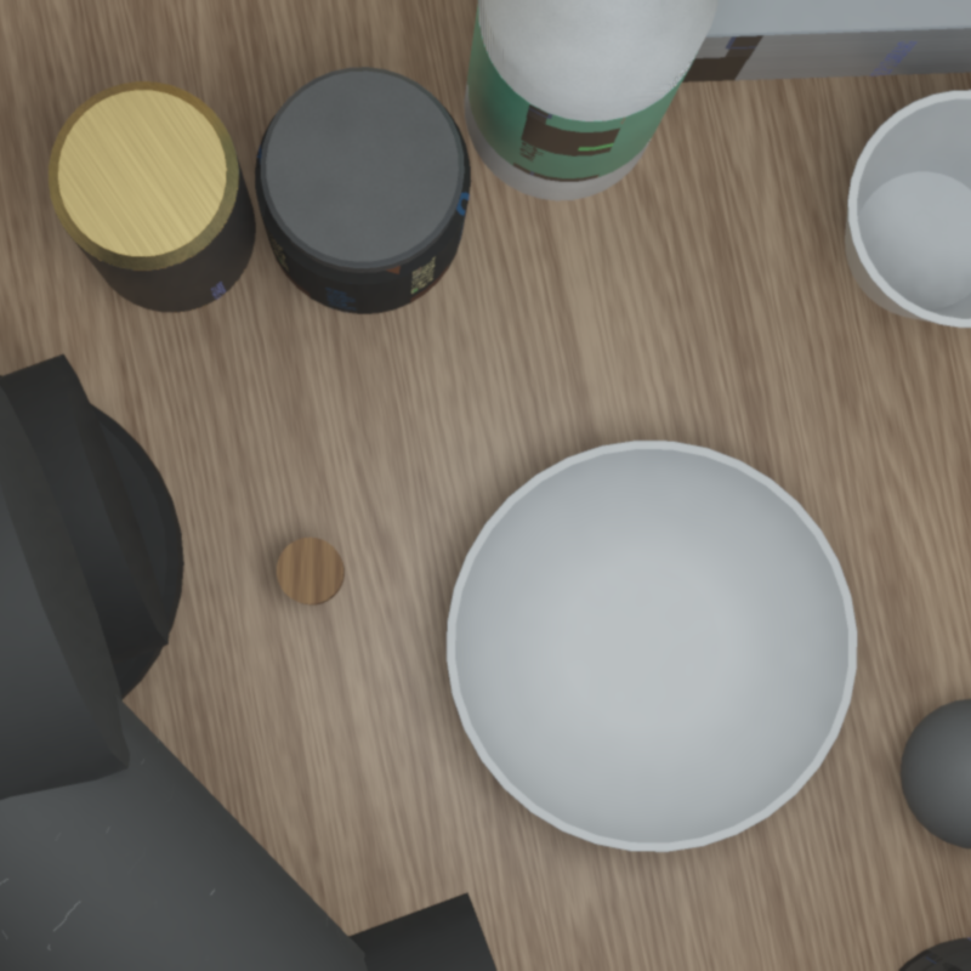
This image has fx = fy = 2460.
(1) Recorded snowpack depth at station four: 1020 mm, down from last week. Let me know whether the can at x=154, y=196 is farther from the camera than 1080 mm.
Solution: nope
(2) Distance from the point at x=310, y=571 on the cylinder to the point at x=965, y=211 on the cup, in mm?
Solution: approx. 294 mm
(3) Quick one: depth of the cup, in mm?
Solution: approx. 963 mm
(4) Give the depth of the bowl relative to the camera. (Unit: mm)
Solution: approx. 954 mm
